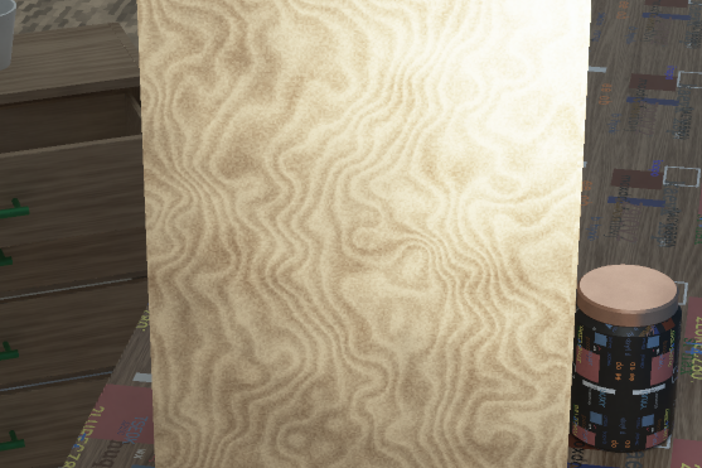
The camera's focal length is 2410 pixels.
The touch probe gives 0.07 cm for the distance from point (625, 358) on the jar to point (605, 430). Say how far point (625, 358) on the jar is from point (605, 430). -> I think there's been a mix-up: it looks like 0.07 m, not 0.07 cm.
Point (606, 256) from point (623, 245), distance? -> Approximately 0.03 m.
